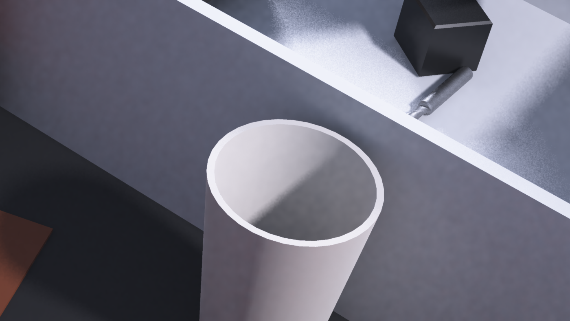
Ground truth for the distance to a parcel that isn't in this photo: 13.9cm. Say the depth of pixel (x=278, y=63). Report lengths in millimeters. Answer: Close to 576 mm.
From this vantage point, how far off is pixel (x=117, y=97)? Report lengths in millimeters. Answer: Depth: 645 mm.
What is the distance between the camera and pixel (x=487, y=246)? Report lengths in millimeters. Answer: Depth: 565 mm.
